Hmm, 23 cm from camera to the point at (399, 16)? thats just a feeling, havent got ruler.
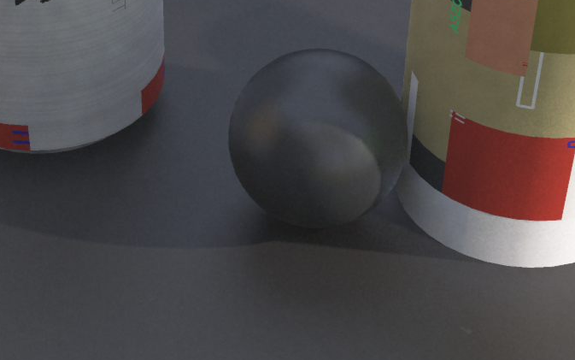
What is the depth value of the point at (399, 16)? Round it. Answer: 43 cm
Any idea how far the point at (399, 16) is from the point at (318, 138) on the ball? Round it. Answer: 11 cm
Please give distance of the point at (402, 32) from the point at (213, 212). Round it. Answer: 9 cm
